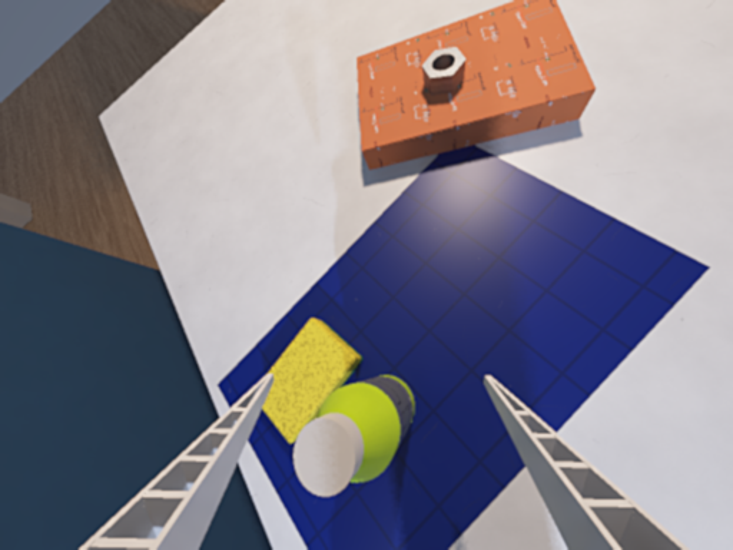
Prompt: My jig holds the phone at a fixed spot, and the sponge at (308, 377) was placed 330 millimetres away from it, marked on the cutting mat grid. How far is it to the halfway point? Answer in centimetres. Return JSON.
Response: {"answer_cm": 16.5}

